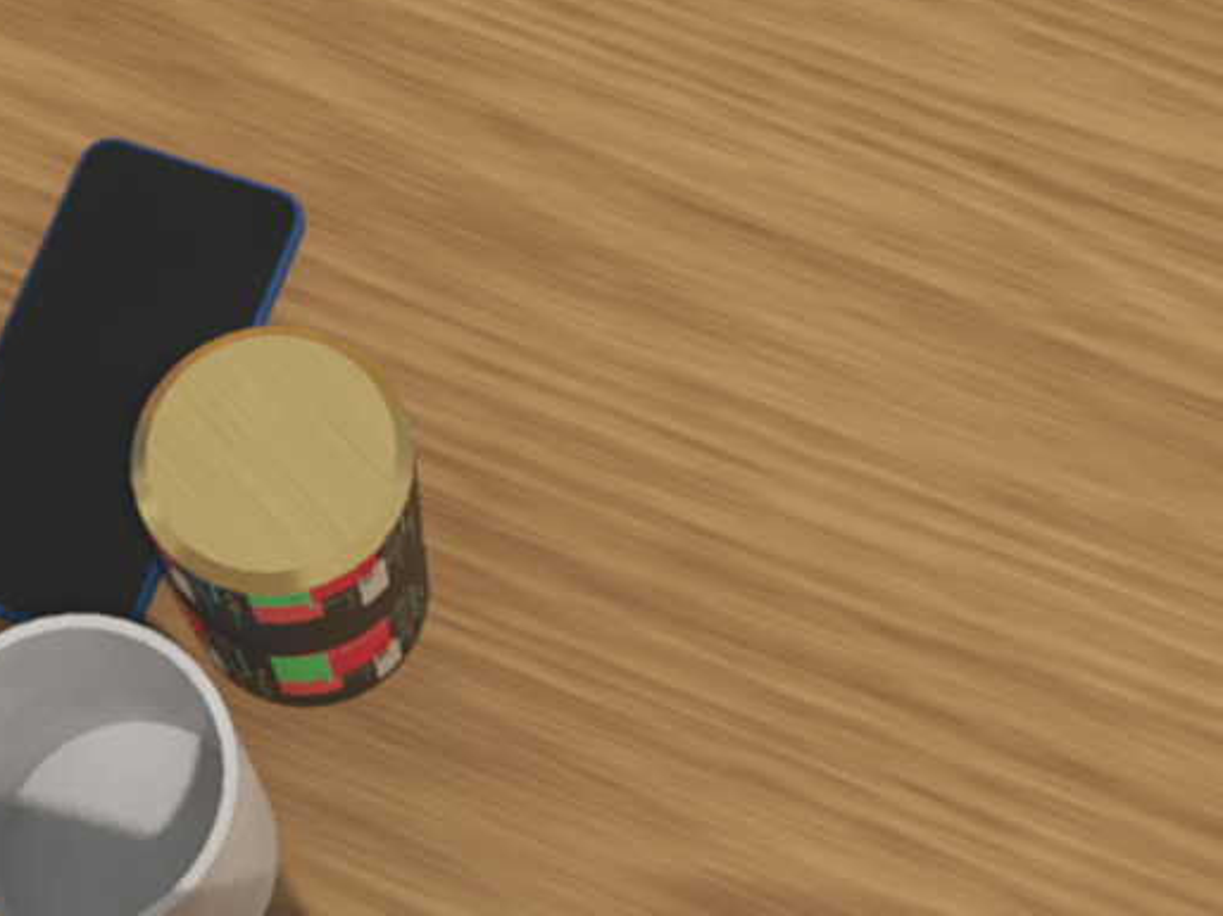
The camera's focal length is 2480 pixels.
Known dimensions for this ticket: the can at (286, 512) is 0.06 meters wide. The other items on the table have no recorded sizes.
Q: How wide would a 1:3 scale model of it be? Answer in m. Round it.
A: 0.02 meters.
